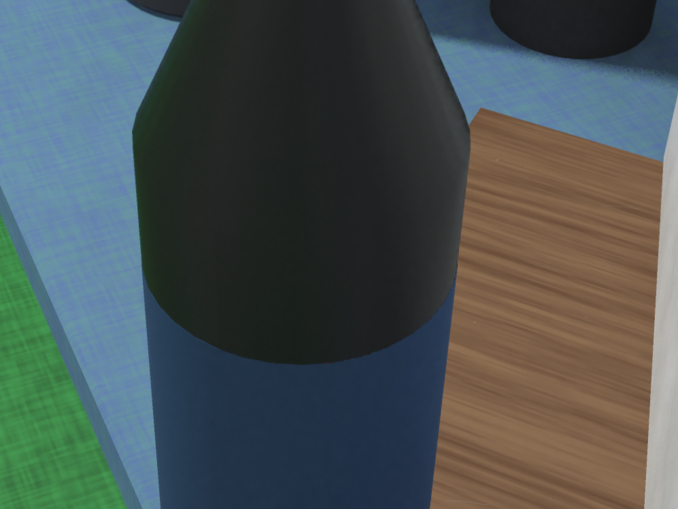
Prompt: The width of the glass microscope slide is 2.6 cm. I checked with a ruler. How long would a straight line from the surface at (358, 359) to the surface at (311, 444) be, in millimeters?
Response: 29 millimetres

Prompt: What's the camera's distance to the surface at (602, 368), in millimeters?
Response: 546 millimetres

